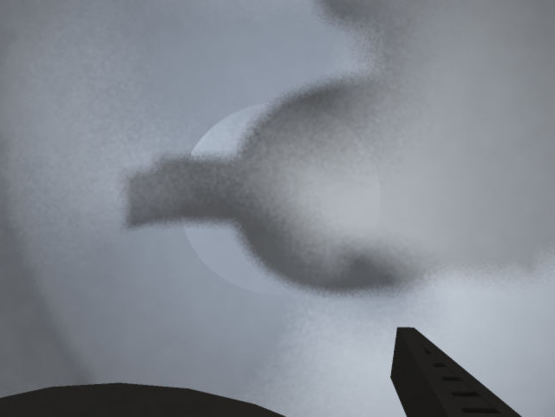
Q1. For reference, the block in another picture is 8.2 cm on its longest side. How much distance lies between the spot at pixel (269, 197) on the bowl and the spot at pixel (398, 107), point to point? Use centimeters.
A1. Straight line: 5.5 cm.

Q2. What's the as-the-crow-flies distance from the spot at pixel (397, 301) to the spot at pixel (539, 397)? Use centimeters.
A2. Somewhere around 5.5 cm.

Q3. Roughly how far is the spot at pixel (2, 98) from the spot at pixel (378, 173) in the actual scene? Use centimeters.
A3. Straight line: 12.5 cm.

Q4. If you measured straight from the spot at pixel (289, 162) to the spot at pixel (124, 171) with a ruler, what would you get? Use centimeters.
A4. I'd say 5.9 cm.

